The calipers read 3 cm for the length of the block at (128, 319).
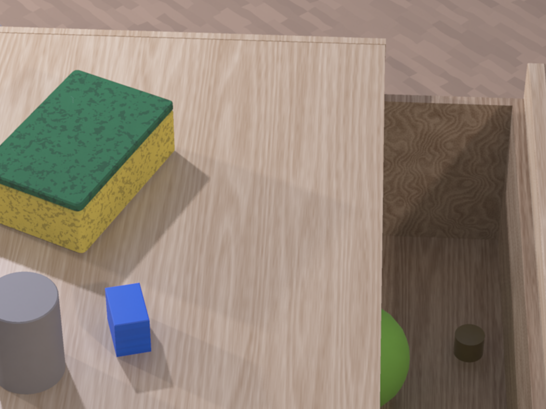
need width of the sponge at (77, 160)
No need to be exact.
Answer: 6 cm
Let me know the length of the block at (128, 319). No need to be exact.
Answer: 3 cm
